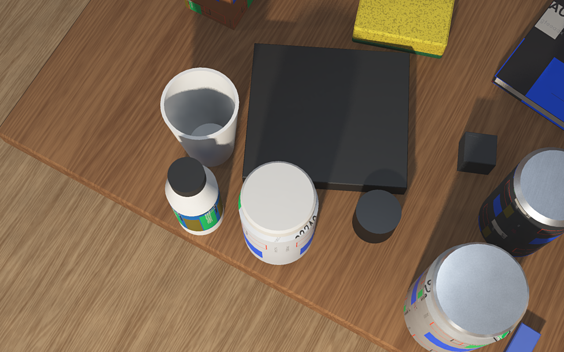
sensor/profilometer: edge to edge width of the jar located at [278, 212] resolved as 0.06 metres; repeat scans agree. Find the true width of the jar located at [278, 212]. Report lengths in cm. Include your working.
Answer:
Actual size ≈ 6.0 cm (given)
So the width is 6.0 cm.
